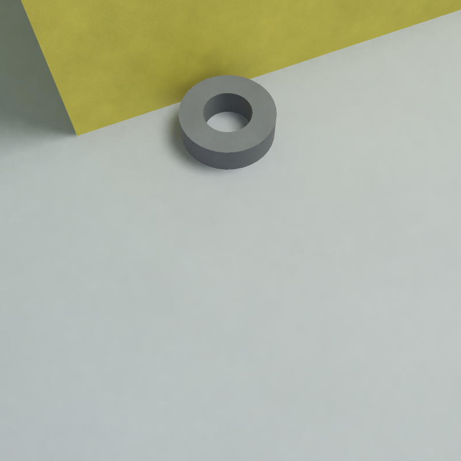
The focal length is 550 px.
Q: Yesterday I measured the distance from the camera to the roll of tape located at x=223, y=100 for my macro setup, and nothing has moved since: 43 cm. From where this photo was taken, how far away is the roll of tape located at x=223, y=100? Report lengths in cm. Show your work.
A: Distance from the camera = 43.0 cm (given)
So the depth is 43.0 cm.
